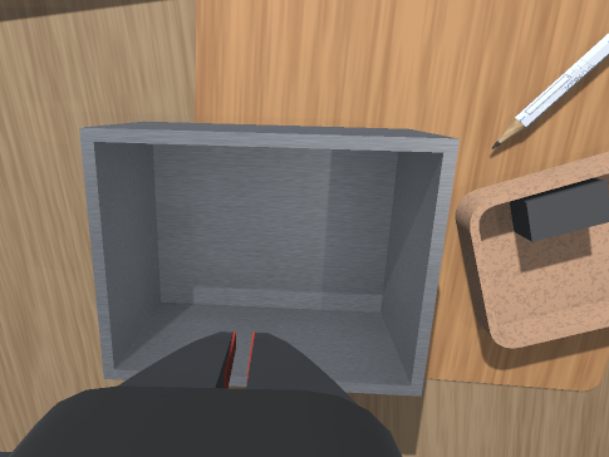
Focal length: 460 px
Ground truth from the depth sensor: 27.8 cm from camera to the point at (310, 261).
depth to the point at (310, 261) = 27.8 cm
